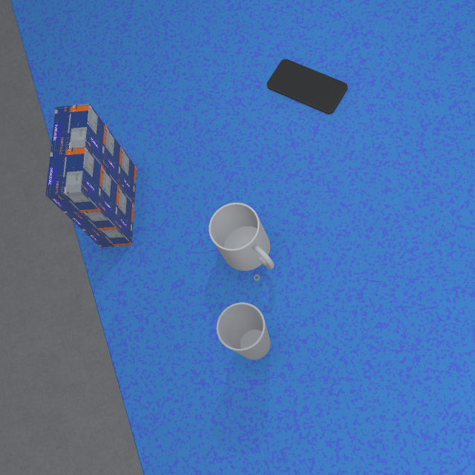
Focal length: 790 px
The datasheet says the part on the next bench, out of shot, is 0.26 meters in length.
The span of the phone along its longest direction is 0.14 meters.
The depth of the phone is 1.46 meters.
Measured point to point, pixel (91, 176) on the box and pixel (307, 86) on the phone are 0.45 meters apart.
